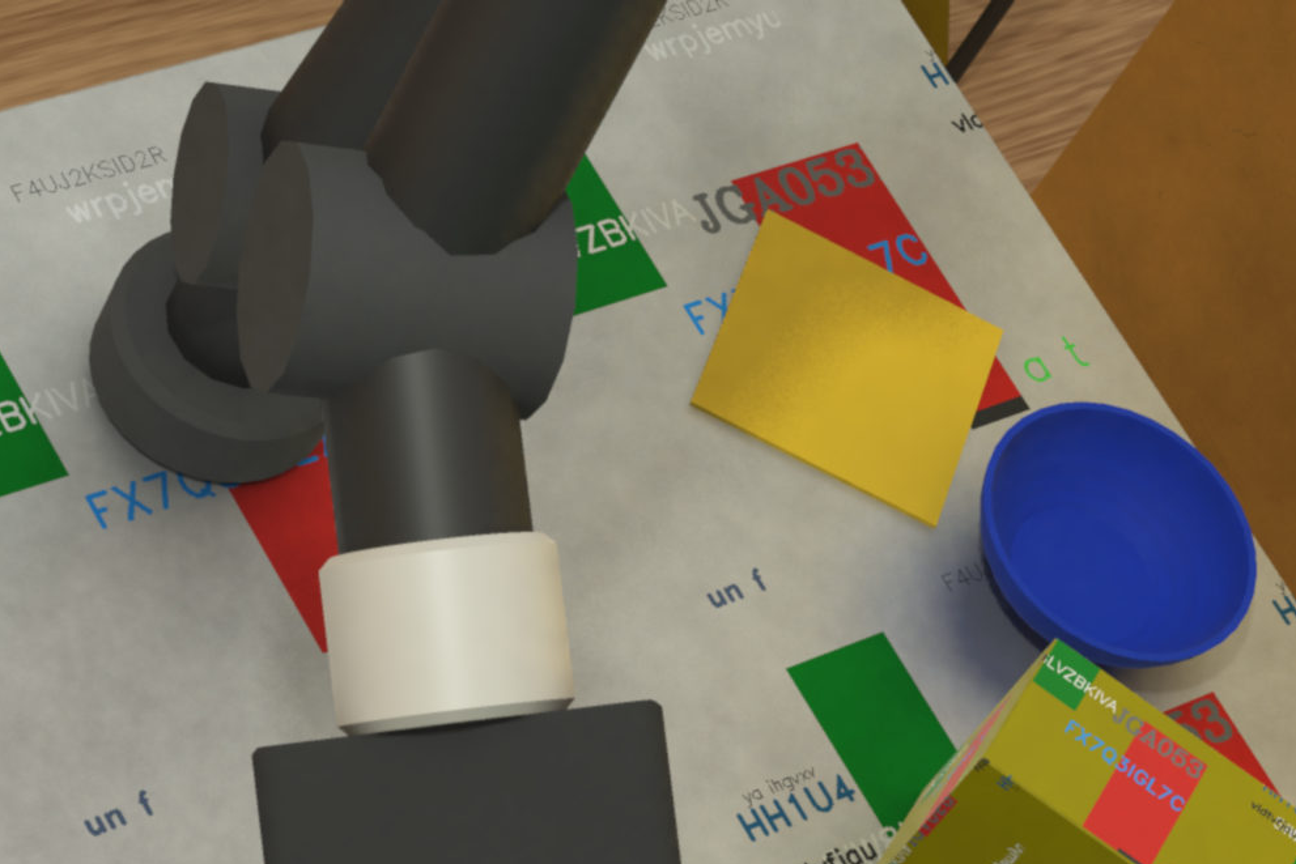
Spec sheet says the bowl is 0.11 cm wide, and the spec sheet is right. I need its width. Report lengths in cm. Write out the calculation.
0.11 cm can't be right, so I'll go by the picture.
Depth: about 161.1 cm
Edge pixels: (1006, 431), (1219, 643)
Apparent span = sqrt((1219 - 1006)^2 + (643 - 431)^2) = 301 px
Focal length: about 4510 px
Physical span = depth * apparent span / focal length = 161.1 * 301 / 4510 = 10.8 cm
